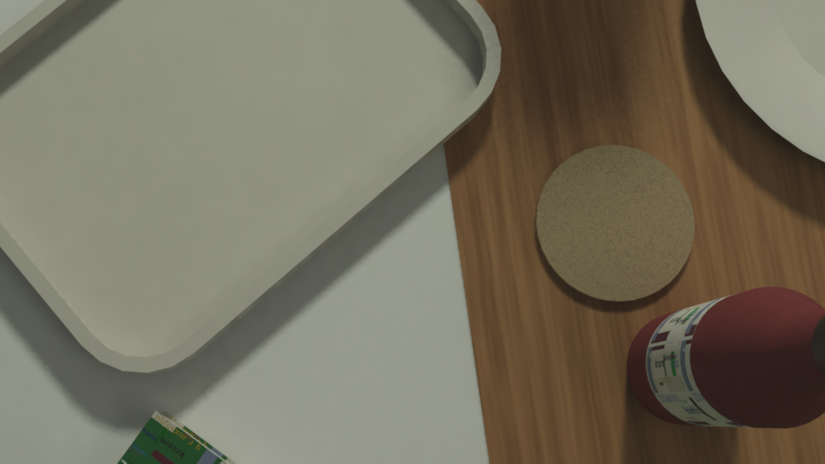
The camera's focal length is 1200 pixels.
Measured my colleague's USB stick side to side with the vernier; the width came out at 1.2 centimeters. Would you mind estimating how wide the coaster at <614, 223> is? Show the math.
Distance from the camera ≈ 65.6 cm
Endpoints: (558, 167), (671, 280)
Span in pixels = √((671 - 558)² + (280 - 167)²) = 160 px
True span = distance from the camera × span in pixels / focal length = 65.6 × 160 / 1200 = 8.7 cm
